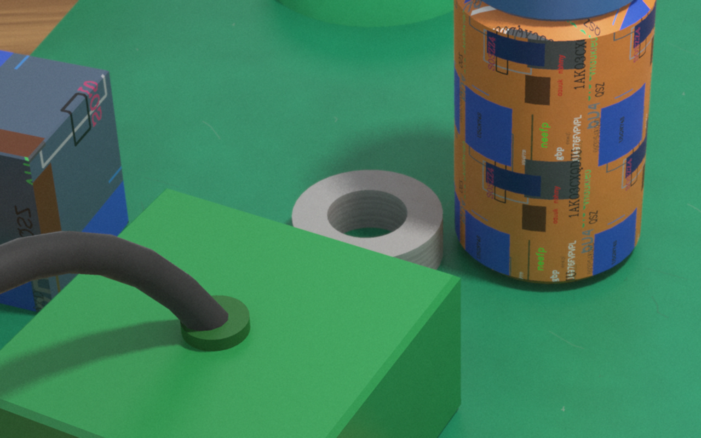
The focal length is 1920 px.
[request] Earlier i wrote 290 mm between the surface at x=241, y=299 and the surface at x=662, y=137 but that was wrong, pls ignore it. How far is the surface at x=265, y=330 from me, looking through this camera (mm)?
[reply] 639 mm
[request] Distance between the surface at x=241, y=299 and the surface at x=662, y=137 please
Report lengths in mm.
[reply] 256 mm
